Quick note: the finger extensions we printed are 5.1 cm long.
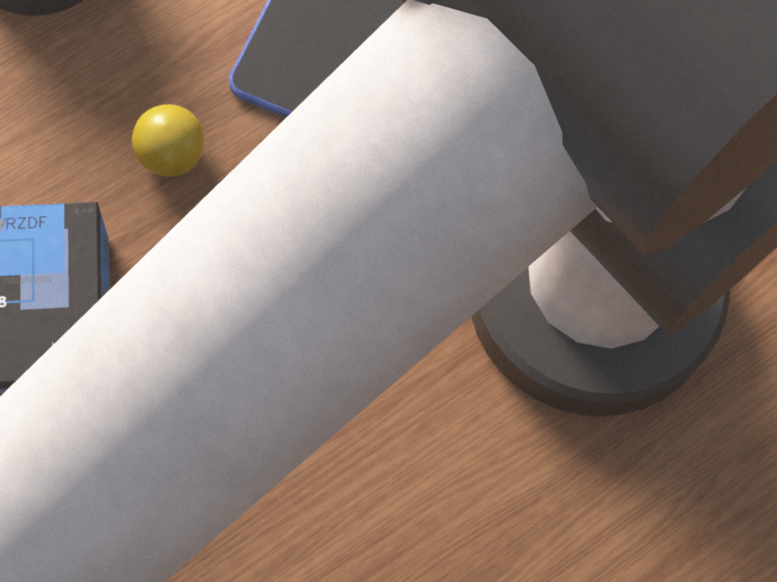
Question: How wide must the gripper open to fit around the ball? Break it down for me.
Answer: Distance from the camera ≈ 85.0 cm
Edge pixels: (132, 144), (203, 136)
Span in pixels = √((203 − 132)² + (144 − 136)²) = 71 px
Focal length ≈ 1550 px
Physical span = distance from the camera × span in pixels / focal length = 85.0 × 71 / 1550 = 3.9 cm
